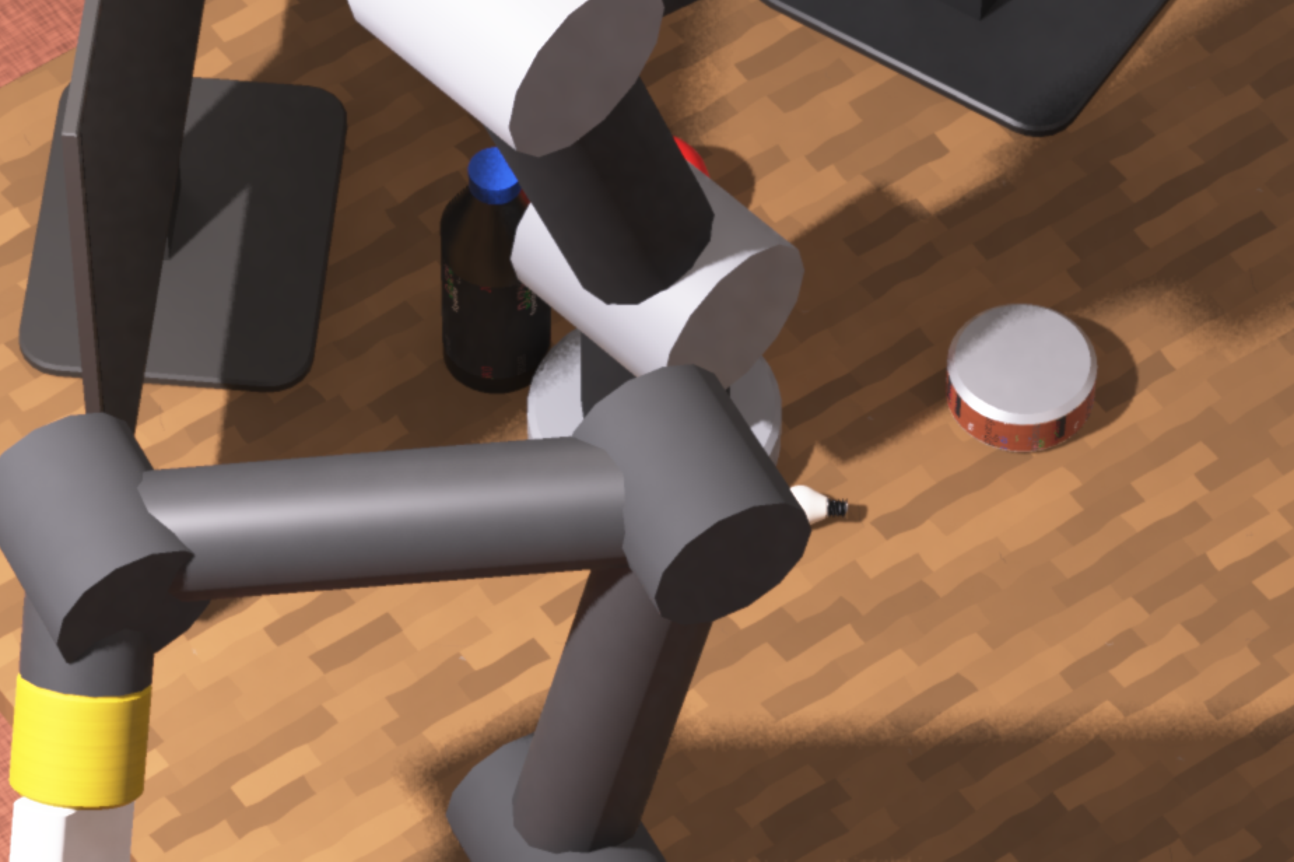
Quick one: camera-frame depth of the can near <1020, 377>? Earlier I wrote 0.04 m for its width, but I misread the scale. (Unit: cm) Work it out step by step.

True size ≈ 8.5 cm
Edges: (946, 377), (1096, 377)
Size in pixels = 1096 - 946 = 150 px
Focal length ≈ 7300 px
Depth = focal length × true size / size in pixels = 7300 × 8.5 / 150 = 413.7 cm
